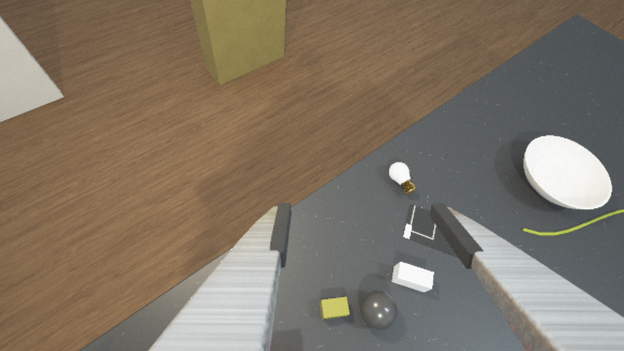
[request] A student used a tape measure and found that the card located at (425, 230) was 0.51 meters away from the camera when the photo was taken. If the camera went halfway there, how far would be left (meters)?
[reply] That would be 0.255 meters.
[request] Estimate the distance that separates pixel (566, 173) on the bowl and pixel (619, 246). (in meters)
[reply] The segment joining pixel (566, 173) on the bowl and pixel (619, 246) has a length of 0.136 meters.
